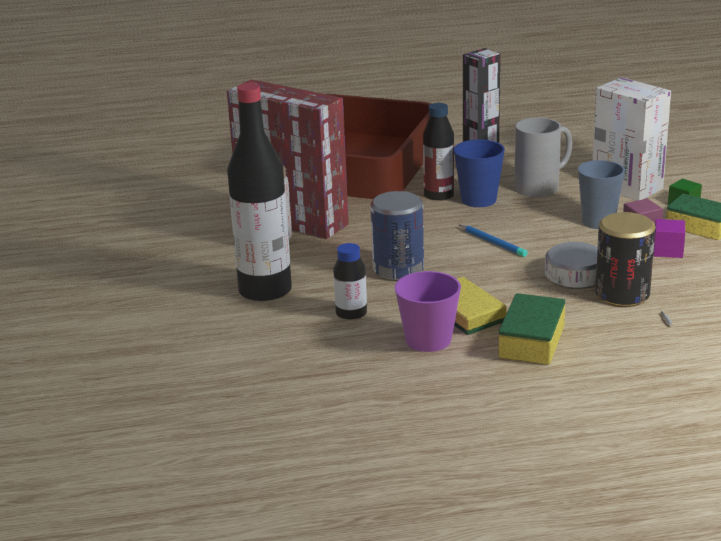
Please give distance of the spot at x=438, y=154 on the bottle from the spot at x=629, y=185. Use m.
Taking depth into account, the spot at x=438, y=154 on the bottle and the spot at x=629, y=185 are 0.31 metres apart.
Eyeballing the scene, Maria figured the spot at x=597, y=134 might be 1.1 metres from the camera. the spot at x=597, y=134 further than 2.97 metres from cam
Nope
